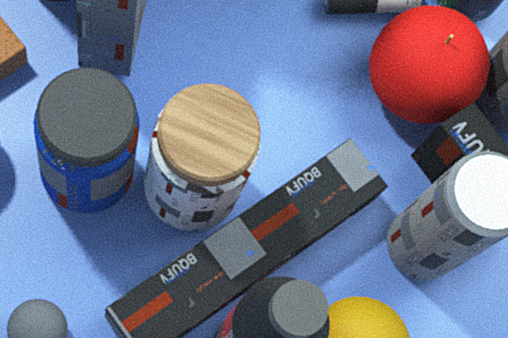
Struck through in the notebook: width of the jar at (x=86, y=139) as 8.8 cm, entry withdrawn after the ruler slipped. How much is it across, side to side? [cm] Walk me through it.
Depth ~ 63.1 cm
Edge pixels: (35, 140), (136, 140)
Span in pixels = 136 - 35 = 101 px
Focal length ~ 1030 px
Real span = depth * span in pixels / focal length = 63.1 * 101 / 1030 = 6.2 cm
